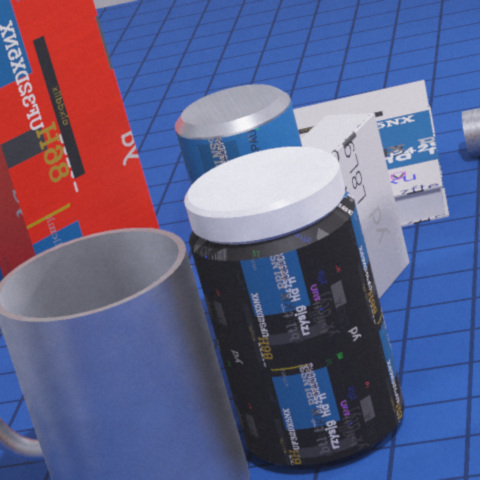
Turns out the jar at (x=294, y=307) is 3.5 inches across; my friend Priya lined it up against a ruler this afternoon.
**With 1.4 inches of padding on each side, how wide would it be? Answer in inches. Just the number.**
6.3

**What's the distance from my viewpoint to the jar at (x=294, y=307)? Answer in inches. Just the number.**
38

